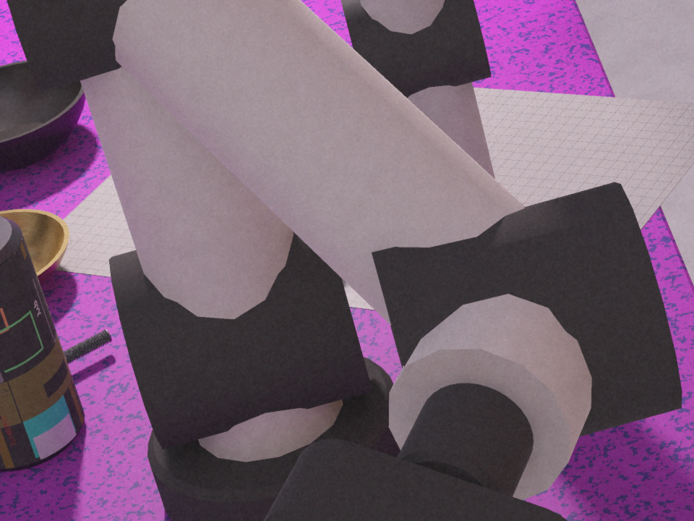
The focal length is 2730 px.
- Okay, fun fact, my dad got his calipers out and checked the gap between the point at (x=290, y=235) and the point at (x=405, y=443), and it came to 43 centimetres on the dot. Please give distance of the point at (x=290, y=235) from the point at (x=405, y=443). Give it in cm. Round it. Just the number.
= 43
